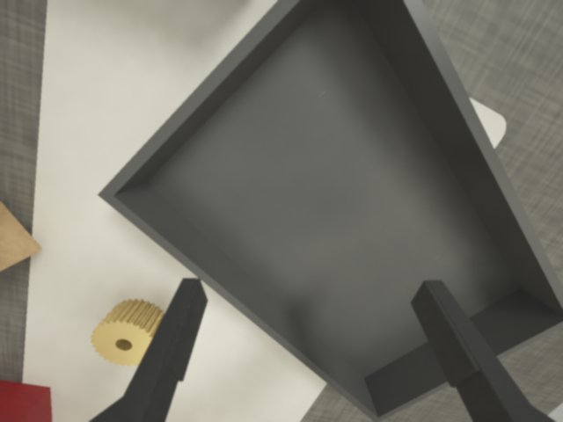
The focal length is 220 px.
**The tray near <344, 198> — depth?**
about 13.7 cm

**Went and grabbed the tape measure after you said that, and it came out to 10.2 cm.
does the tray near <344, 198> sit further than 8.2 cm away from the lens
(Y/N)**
Y

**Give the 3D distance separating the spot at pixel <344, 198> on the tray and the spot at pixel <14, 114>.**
about 14.1 cm

